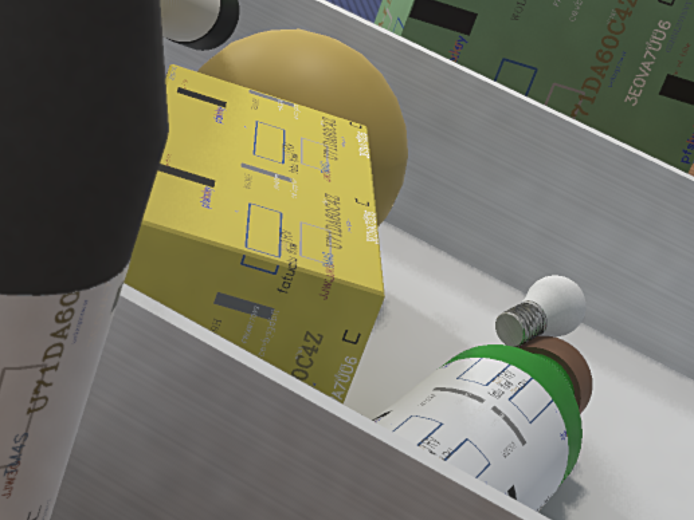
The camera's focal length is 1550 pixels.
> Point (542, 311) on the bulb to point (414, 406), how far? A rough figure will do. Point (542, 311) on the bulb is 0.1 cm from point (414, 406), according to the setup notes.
It looks closer to 0.1 meters, so I'd double-check that 0.1 cm.
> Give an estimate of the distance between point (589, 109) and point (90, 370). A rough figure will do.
about 0.5 meters
